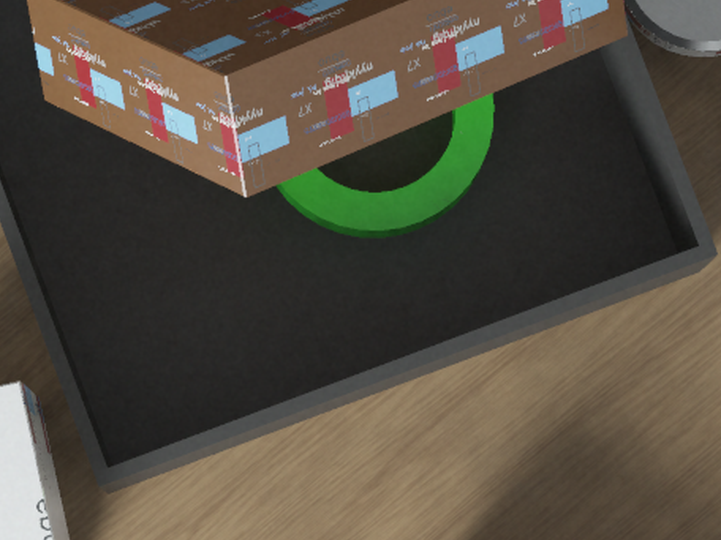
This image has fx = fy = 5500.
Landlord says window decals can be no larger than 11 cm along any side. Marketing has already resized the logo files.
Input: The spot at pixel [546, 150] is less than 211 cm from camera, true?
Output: no
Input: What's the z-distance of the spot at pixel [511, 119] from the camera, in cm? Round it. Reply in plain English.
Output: Roughly 262 cm.
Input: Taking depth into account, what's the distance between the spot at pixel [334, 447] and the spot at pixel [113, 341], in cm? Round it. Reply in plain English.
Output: They're about 12 cm apart.
